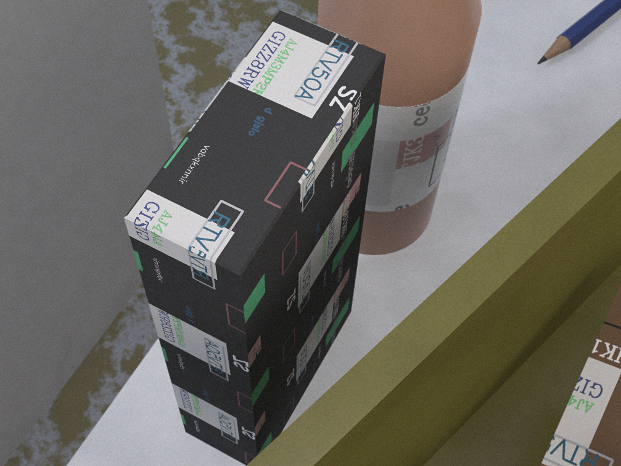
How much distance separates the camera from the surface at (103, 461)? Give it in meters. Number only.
0.405
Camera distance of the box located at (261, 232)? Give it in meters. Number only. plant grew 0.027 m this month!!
0.254
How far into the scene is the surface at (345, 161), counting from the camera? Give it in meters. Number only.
0.299
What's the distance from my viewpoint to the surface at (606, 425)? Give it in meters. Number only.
0.349
